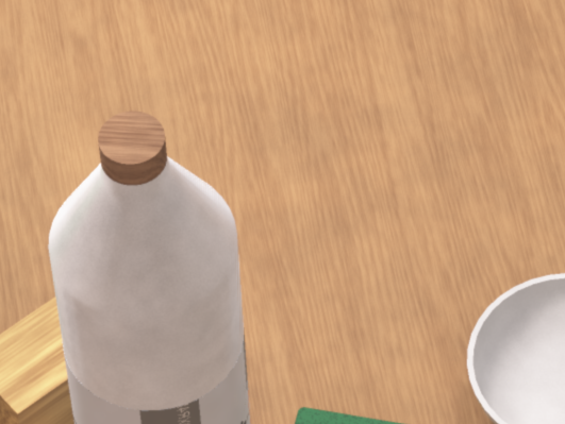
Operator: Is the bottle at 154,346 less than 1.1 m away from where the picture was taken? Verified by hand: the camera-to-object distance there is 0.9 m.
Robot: Yep
